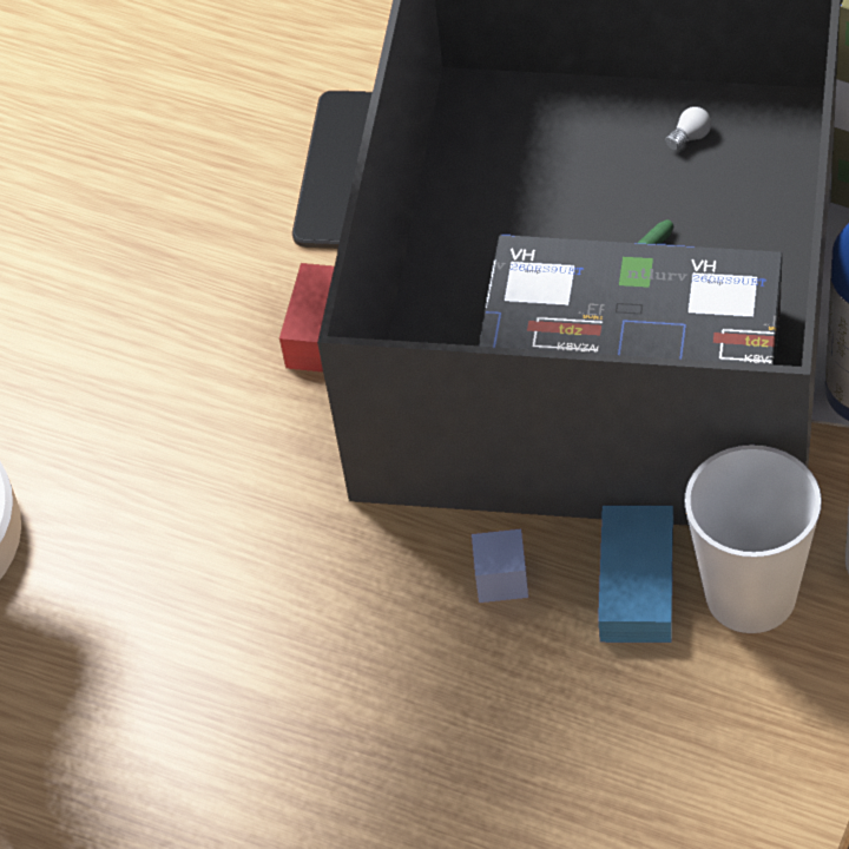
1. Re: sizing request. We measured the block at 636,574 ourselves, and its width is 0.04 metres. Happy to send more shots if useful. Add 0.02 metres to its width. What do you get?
0.06 metres
